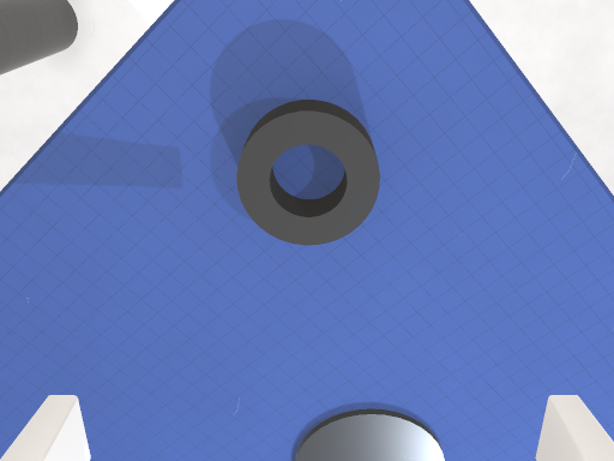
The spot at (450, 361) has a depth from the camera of 29.6 centimeters.
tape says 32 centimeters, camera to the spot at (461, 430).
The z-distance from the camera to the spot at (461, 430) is 32 centimeters.
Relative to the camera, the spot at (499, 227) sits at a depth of 26.4 centimeters.
